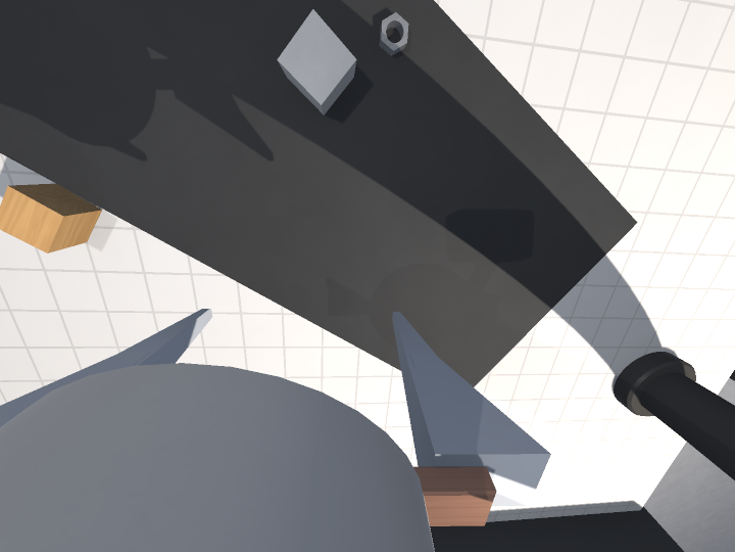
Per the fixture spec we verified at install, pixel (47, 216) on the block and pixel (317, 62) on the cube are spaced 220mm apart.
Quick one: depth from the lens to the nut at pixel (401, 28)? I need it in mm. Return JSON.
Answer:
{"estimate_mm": 198}
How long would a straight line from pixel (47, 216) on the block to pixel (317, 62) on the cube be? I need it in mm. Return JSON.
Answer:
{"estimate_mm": 220}
